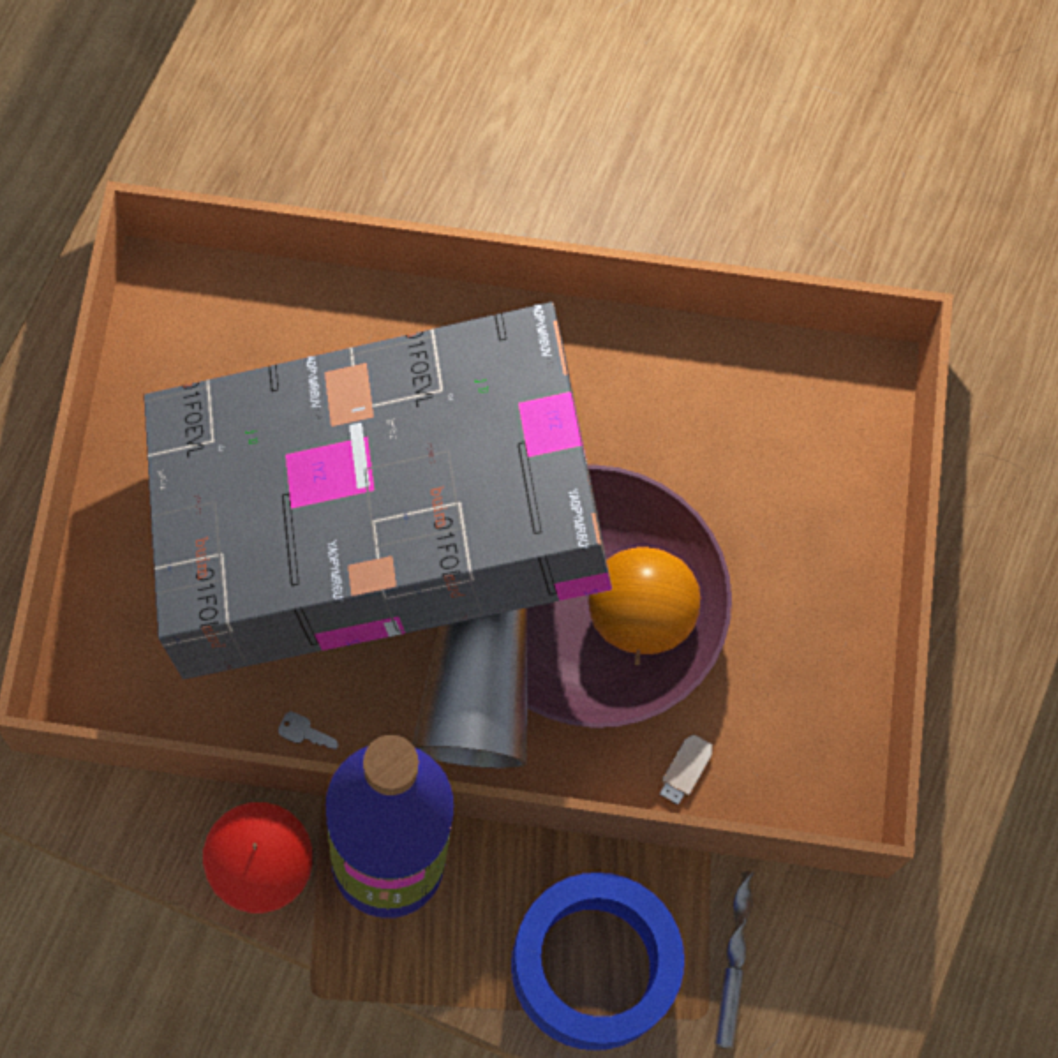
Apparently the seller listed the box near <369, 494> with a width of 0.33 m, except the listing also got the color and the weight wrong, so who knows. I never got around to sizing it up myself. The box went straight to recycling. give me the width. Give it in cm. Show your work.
Distance ≈ 142.6 cm
Endpoints: (152, 536), (582, 446)
Size in pixels = √((582 - 152)² + (536 - 446)²) = 439 px
Focal length ≈ 2210 px
Actual size = distance · size in pixels / focal length = 142.6 · 439 / 2210 = 28.3 cm
